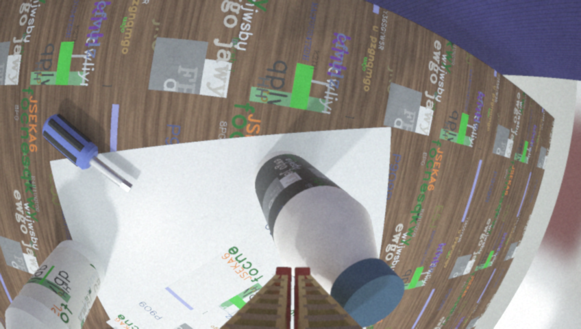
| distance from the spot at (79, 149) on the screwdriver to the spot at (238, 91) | 15.2 centimetres. |
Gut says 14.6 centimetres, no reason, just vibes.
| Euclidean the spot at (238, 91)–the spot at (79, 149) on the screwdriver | 15.2 centimetres. |
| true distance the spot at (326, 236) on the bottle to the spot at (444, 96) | 26.8 centimetres. |
